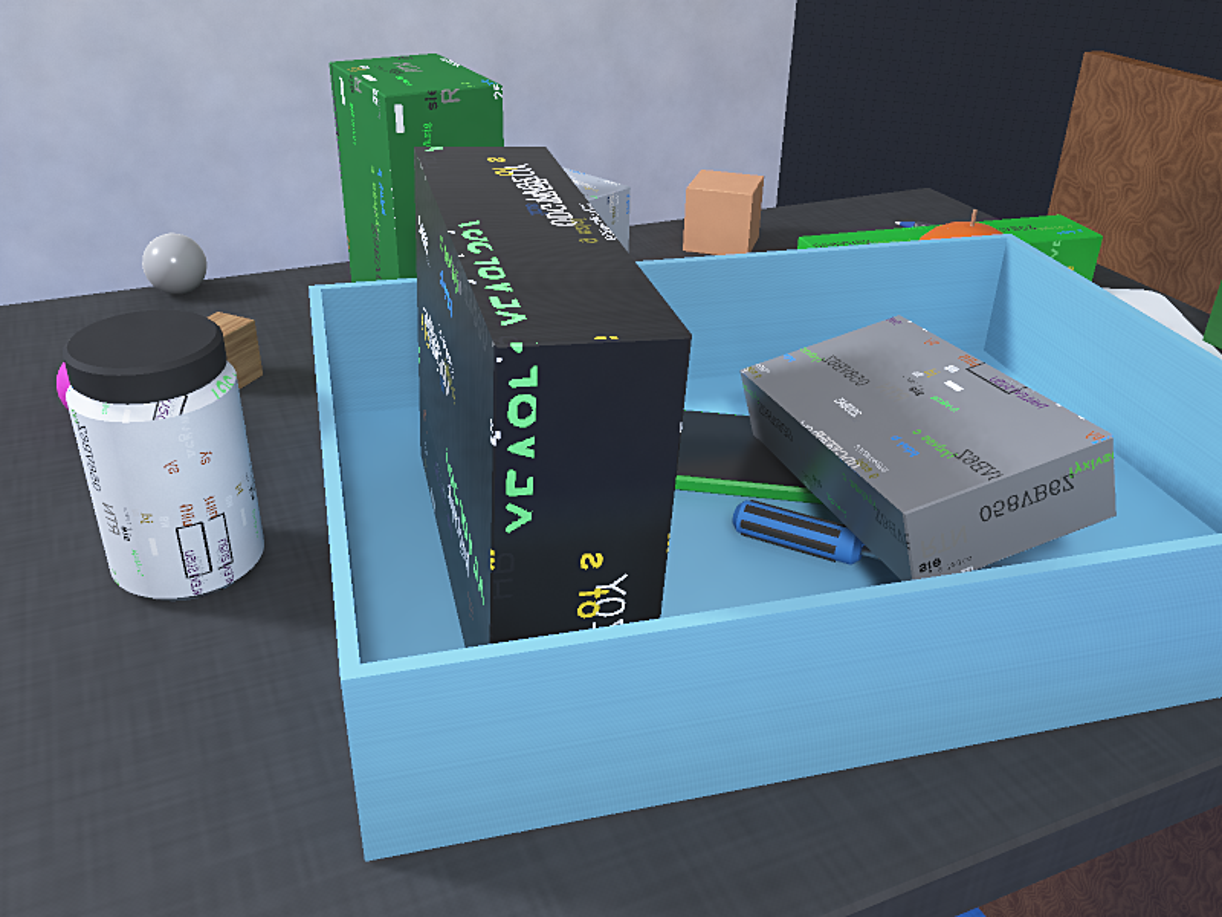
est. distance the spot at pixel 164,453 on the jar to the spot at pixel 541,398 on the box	18 cm.
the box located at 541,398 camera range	32 cm.
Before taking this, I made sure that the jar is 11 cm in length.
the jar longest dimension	11 cm.
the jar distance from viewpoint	40 cm.
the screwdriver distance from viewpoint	46 cm.
